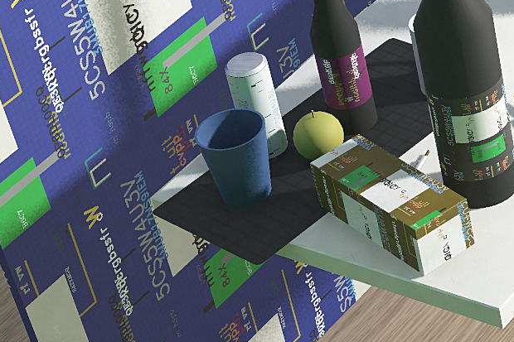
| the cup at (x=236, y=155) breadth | 8cm |
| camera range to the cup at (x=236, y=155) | 213cm |
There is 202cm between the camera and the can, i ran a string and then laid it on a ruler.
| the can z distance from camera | 202cm |
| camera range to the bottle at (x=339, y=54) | 201cm |
